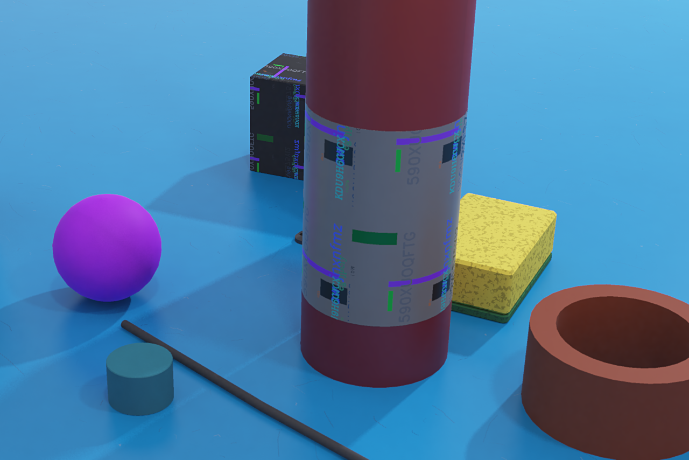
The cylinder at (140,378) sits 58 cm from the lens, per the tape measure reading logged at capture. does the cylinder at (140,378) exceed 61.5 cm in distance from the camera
no
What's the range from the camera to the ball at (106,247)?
65.1 cm
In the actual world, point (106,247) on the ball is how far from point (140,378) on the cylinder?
9.8 cm
